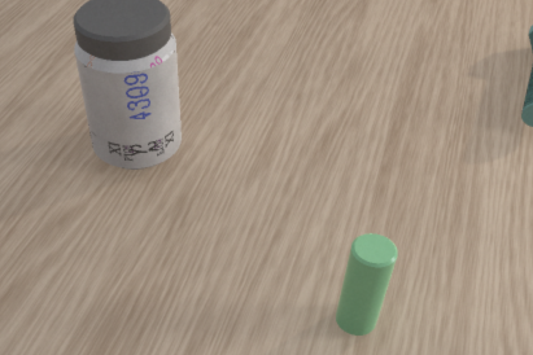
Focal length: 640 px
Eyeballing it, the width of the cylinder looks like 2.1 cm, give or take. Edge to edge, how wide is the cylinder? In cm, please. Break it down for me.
Distance from the camera ≈ 30.7 cm
Endpoints: (344, 279), (386, 289)
Size in the image = √((386 − 344)² + (289 − 279)²) = 43 px
Real size = distance from the camera × size in the image ÷ focal length = 30.7 × 43 ÷ 640 = 2.1 cm
